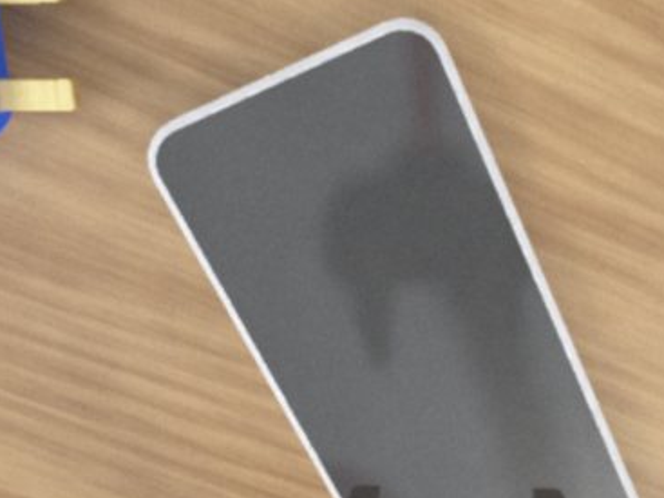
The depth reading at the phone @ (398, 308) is 19.5 centimetres.
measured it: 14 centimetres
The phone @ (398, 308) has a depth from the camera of 14 centimetres.
